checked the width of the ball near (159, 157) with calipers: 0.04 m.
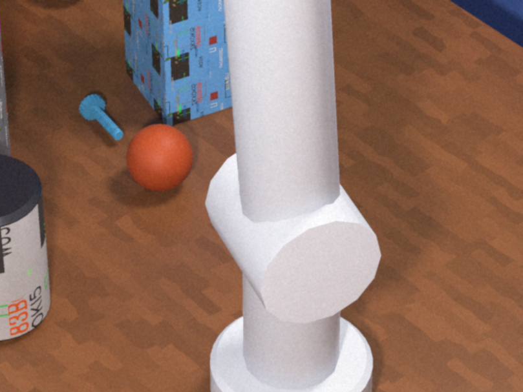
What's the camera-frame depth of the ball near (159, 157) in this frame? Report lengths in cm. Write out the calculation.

Real span ≈ 4.0 cm (given)
Edge pixels: (126, 157), (192, 157)
Span in the image = 192 - 126 = 66 px
Focal length ≈ 2710 px
Depth = focal length * real span / span in the image = 2710 * 4.0 / 66 = 164.2 cm
